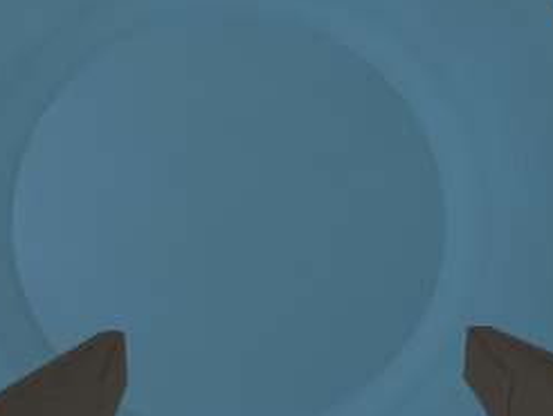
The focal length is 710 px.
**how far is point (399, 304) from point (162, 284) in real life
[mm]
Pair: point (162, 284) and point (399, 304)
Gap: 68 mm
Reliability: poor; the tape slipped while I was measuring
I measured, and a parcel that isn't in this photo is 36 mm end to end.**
Roughly 80 mm

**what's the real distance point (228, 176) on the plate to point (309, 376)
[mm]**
Roughly 76 mm

